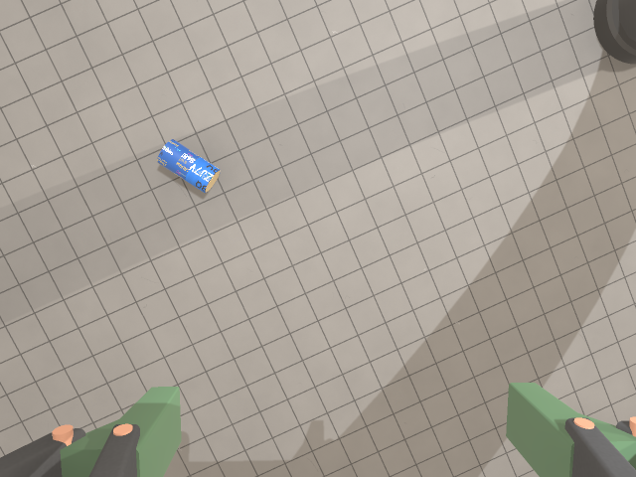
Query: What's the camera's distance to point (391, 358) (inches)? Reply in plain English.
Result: The camera is separated from point (391, 358) by 16.7 in.
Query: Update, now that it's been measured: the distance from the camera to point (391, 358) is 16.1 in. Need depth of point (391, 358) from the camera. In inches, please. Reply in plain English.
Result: Point (391, 358) sits 16.1 in from the camera.
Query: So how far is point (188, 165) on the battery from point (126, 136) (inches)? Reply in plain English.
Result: Straight-line distance, point (188, 165) on the battery to point (126, 136): 2.8 in.
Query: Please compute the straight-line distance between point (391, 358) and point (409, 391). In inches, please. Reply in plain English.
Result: Between point (391, 358) and point (409, 391), the distance is 1.5 in.
